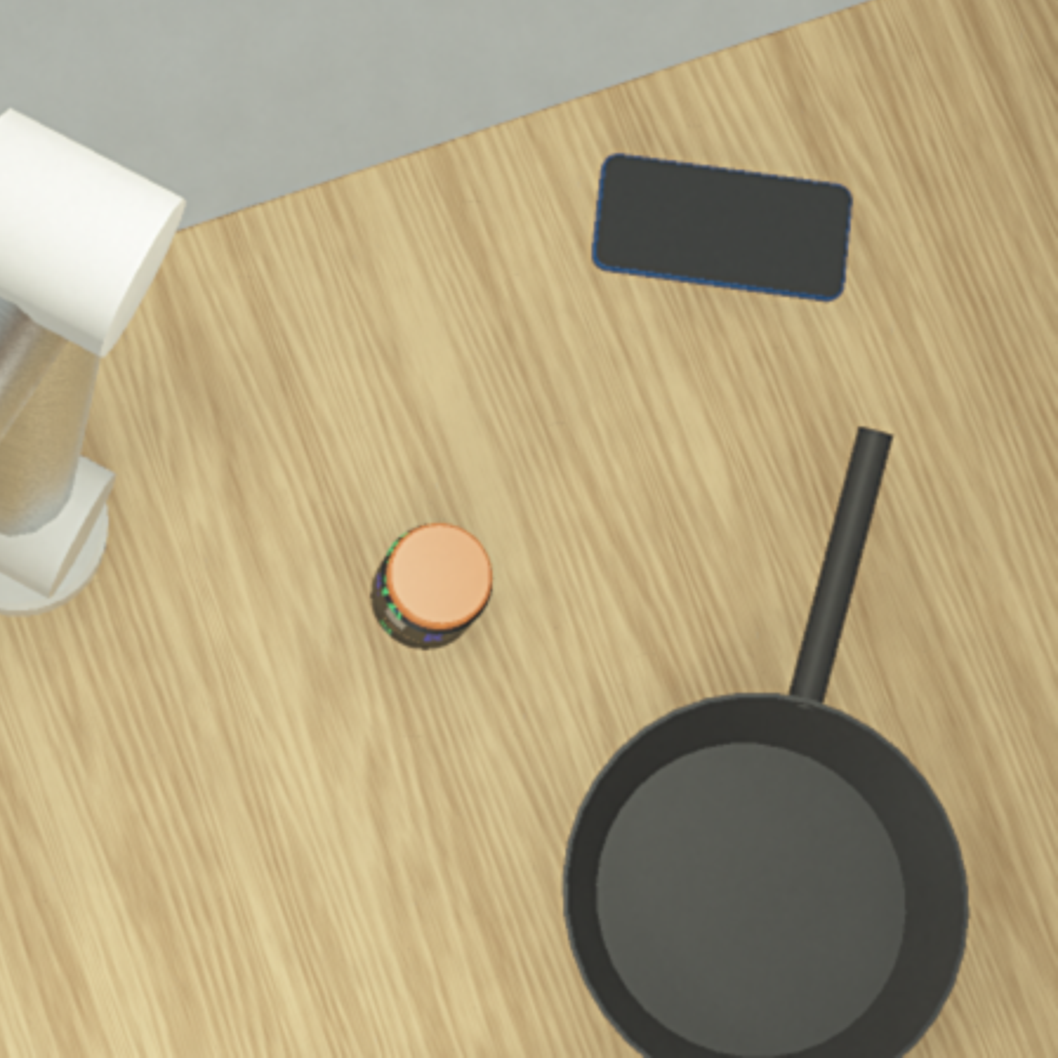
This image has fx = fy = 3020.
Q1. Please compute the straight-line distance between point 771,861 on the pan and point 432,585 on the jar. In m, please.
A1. Approx. 0.28 meters.

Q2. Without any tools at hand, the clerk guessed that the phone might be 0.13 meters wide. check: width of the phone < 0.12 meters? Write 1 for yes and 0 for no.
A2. 1

